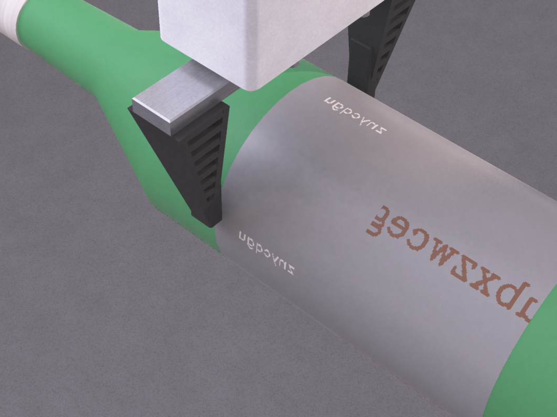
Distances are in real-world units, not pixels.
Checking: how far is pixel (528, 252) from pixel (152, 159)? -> Measured in 3D, the distance from pixel (528, 252) to pixel (152, 159) is 13.5 centimeters.
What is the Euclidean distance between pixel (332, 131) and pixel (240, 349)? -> Going straight from pixel (332, 131) to pixel (240, 349) covers 141 centimeters.
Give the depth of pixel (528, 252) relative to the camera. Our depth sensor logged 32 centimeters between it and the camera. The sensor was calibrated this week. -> The range from the camera to pixel (528, 252) is 32 centimeters.
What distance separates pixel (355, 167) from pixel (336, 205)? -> Straight-line distance, pixel (355, 167) to pixel (336, 205): 1.4 centimeters.
